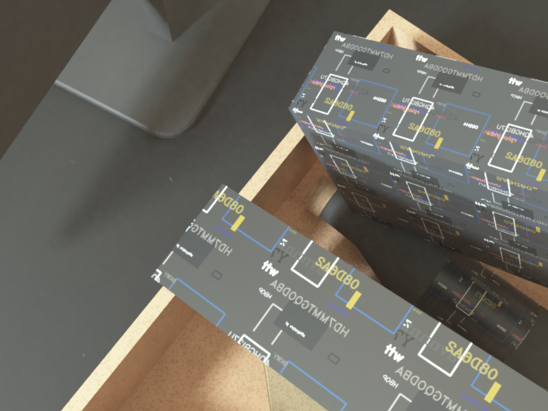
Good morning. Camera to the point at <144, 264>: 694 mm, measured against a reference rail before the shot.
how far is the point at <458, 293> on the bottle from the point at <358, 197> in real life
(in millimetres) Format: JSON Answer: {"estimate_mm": 124}
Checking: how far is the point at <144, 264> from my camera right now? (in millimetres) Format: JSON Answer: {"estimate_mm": 694}
